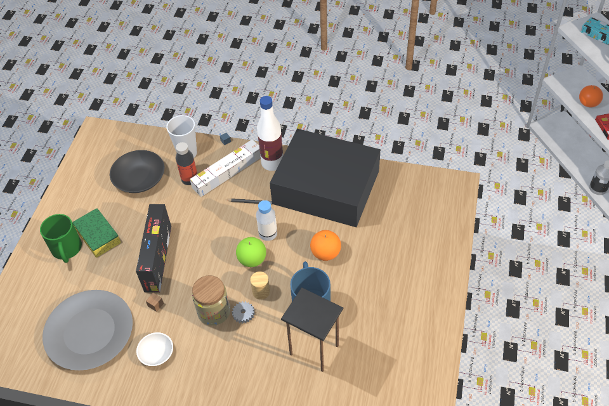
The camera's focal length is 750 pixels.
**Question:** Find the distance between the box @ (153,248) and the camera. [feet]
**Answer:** 5.7ft from the camera.

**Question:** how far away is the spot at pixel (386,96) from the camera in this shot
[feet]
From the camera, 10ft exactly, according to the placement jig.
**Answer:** The stated value is 10ft.

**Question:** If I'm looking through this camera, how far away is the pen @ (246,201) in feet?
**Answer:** The depth is 6.2ft.

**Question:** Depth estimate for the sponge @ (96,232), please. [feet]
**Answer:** Depth: 6ft.

